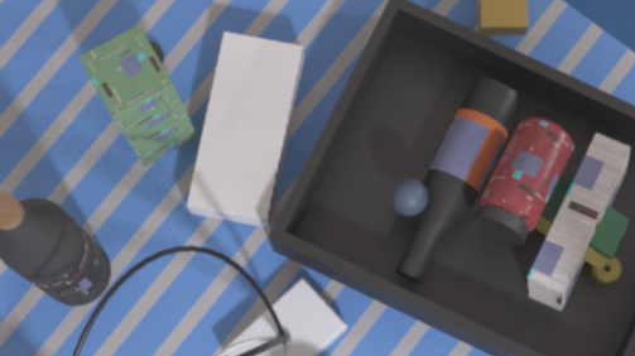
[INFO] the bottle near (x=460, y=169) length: 0.24 meters
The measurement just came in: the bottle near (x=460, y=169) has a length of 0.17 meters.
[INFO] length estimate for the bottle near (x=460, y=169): 0.17 meters
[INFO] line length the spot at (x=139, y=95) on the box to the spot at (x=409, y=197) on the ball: 0.21 meters
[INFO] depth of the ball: 1.03 meters
